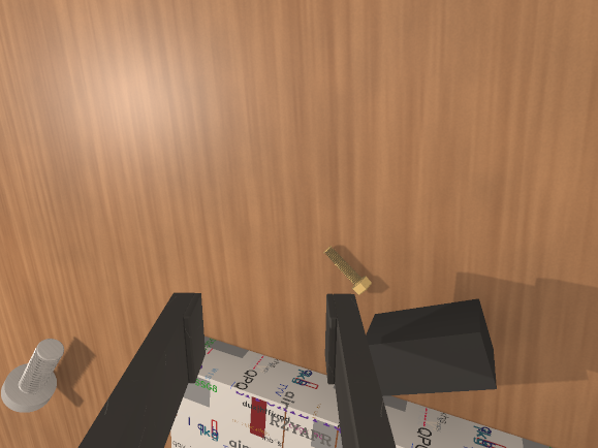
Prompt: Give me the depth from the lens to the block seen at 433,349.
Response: 15.7 cm

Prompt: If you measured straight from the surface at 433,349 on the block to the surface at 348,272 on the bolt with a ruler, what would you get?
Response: 4.7 cm

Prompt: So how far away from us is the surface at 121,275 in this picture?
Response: 24.3 cm

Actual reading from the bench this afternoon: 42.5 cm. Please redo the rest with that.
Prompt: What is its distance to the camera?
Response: 42.5 cm

